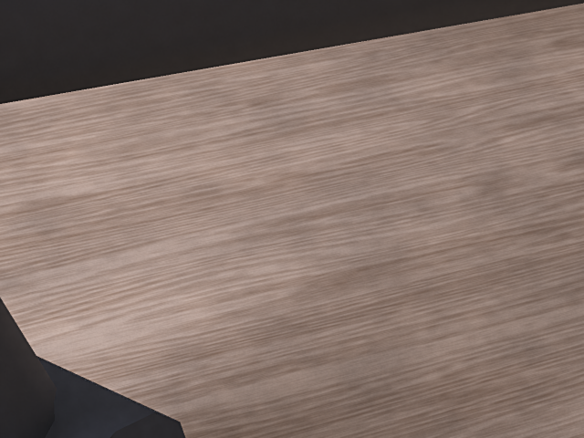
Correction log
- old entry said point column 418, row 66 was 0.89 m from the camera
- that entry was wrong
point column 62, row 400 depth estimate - 0.399 m
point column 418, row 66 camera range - 0.843 m
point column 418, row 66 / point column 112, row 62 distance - 0.571 m
